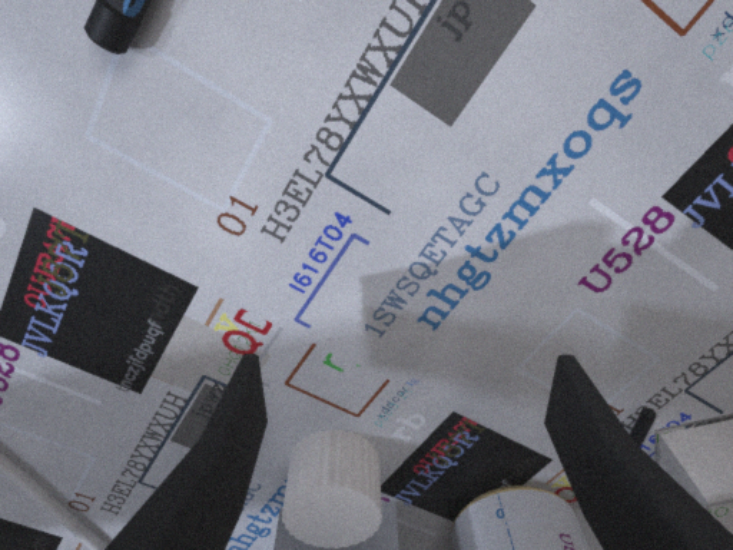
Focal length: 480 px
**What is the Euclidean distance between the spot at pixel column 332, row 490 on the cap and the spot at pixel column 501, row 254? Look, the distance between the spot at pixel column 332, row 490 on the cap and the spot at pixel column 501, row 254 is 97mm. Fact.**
97mm

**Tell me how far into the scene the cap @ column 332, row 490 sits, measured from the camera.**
164mm

